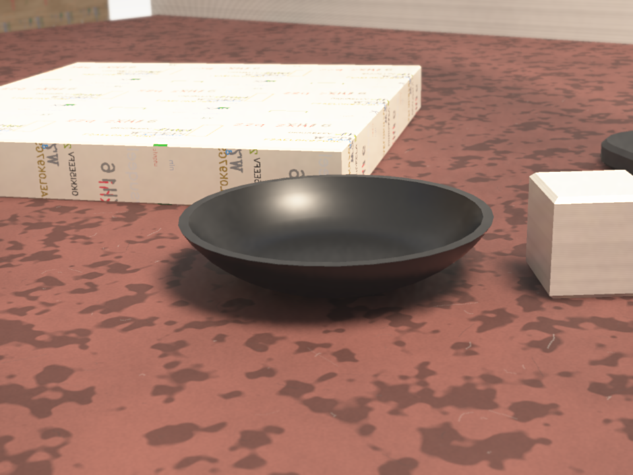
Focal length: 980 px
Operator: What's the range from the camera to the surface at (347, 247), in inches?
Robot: 12 inches
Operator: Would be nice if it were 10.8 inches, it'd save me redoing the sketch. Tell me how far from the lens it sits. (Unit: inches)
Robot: 12 inches
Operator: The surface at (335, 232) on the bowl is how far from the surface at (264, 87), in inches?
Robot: 7 inches
